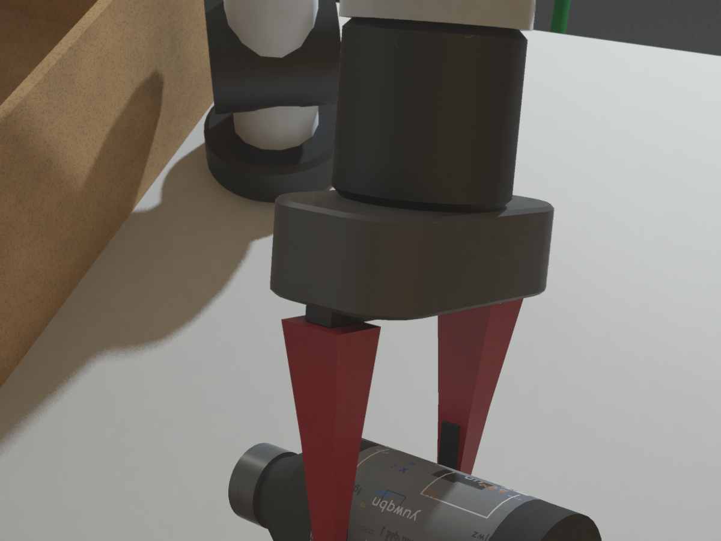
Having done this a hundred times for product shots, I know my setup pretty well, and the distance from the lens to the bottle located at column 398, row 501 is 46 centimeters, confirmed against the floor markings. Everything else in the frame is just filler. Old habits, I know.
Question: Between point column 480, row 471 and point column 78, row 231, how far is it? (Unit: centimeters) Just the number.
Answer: 35.7

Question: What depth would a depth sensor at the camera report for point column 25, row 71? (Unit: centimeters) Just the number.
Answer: 113.8

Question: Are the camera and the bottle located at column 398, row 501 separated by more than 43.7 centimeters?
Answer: yes

